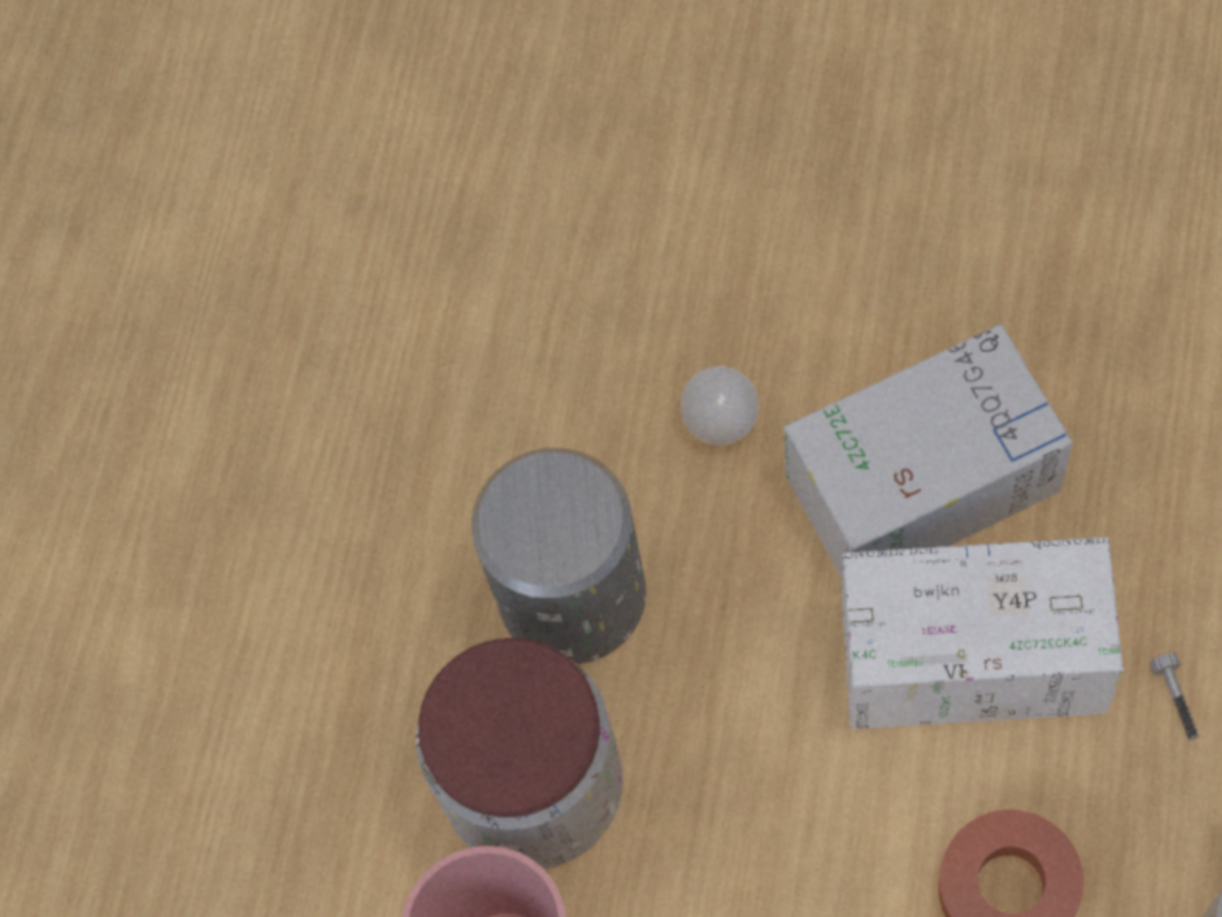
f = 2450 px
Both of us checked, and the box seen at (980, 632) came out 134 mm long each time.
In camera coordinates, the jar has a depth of 1146 mm.
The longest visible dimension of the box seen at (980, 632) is 134 mm.
